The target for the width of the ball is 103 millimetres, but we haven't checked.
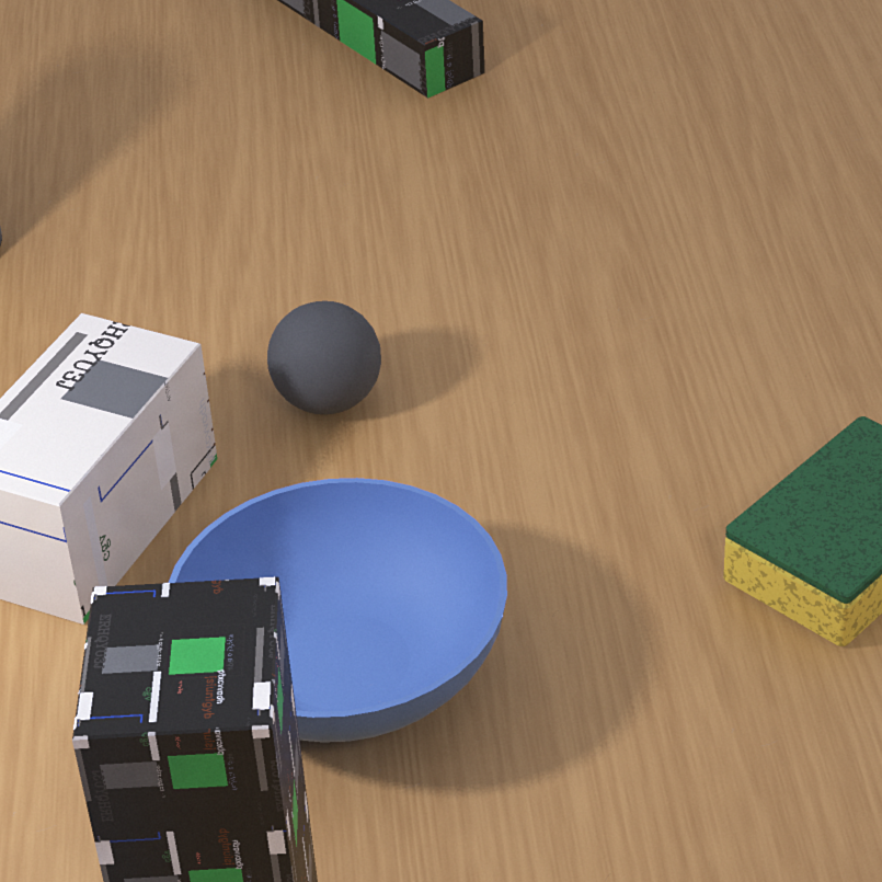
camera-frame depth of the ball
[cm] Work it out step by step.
Real size ≈ 5.5 cm
Edge pixels: (267, 358), (380, 358)
Apparent size = 380 − 267 = 113 px
Focal length ≈ 2250 px
Depth = focal length × real size / apparent size = 2250 × 5.5 / 113 = 109.5 cm
